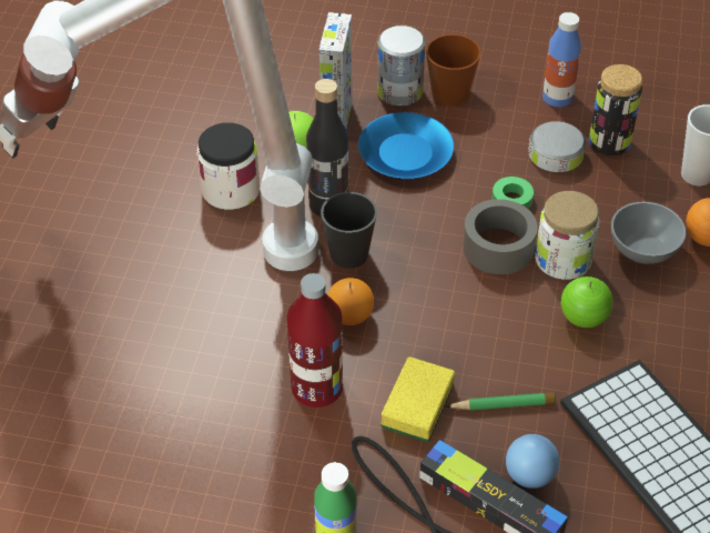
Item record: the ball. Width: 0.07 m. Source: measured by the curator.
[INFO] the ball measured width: 0.07 m
